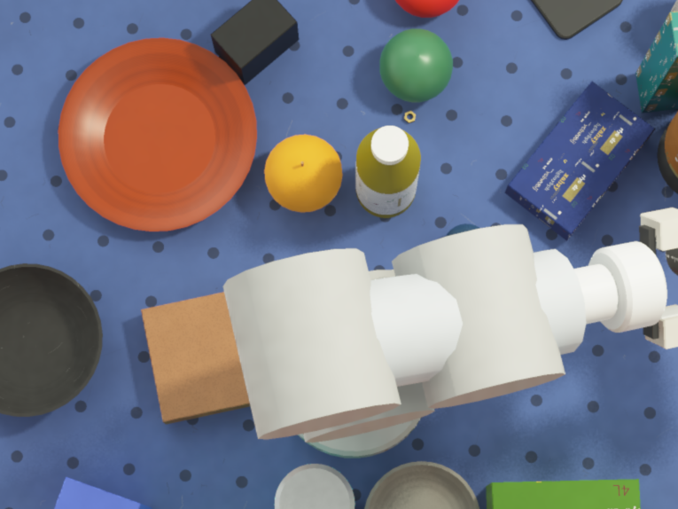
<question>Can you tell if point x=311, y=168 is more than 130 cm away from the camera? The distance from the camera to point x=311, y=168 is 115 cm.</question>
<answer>no</answer>
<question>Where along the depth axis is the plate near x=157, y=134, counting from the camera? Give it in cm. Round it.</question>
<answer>120</answer>
